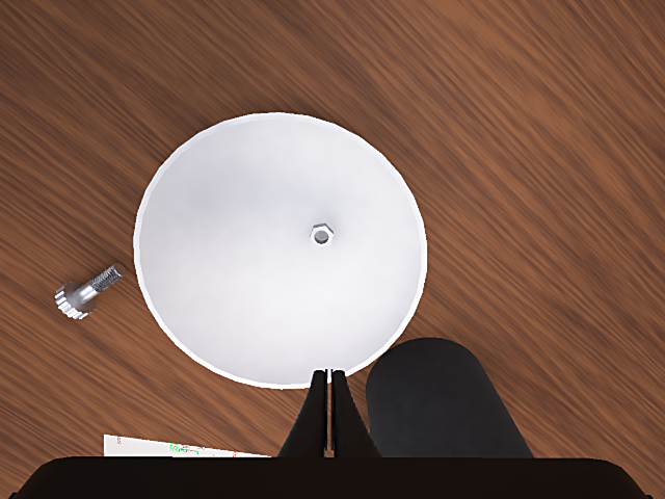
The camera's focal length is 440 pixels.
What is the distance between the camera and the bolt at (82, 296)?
26.8 centimetres

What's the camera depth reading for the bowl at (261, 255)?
27.4 centimetres

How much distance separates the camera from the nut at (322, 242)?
26.7 centimetres

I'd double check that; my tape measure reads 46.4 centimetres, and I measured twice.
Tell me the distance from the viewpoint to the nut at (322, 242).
46.4 centimetres

